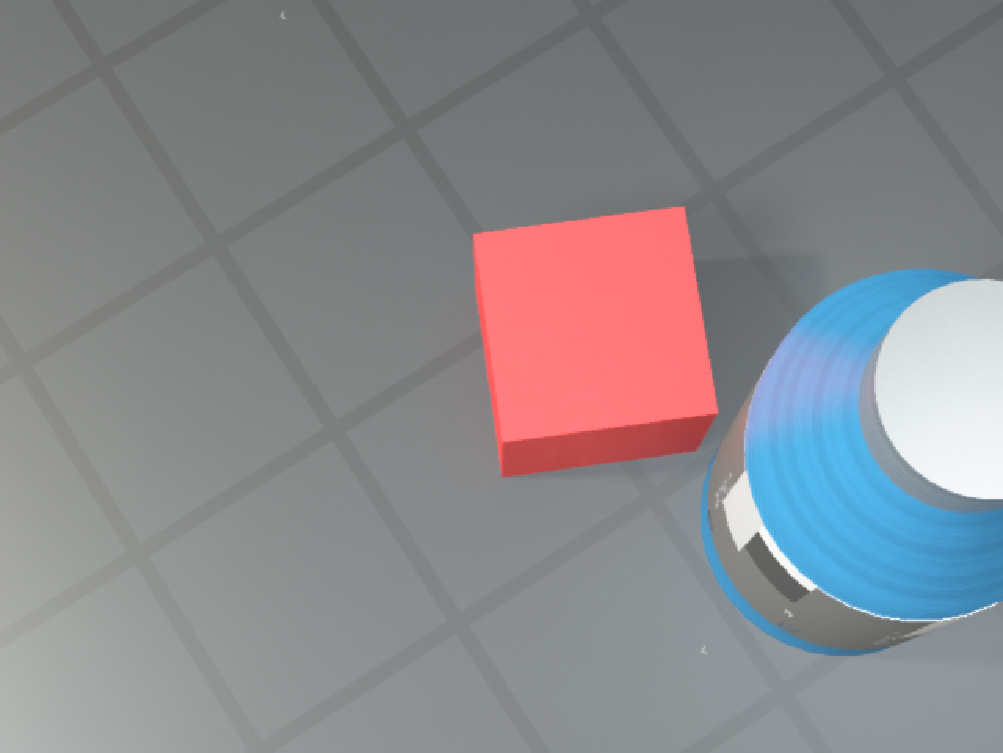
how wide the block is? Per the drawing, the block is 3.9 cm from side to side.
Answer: 3.9 cm
